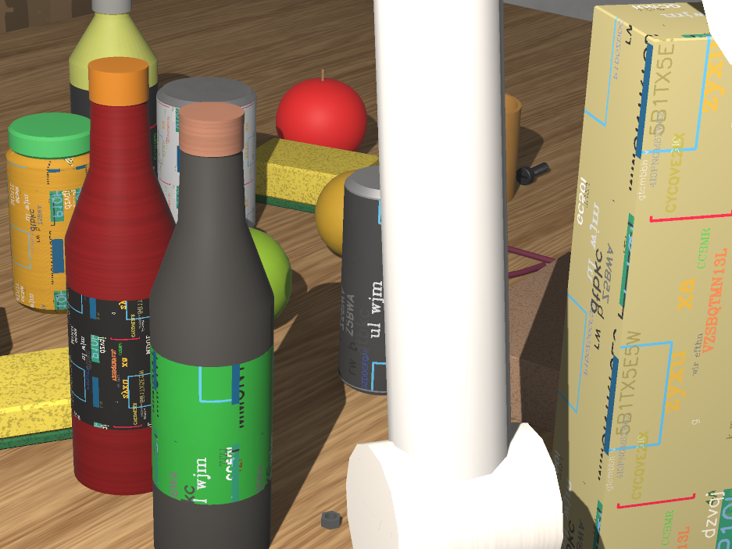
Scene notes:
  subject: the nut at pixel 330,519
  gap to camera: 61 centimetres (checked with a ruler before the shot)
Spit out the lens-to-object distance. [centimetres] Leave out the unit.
61
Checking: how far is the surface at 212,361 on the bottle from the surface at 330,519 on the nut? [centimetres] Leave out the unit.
9.9
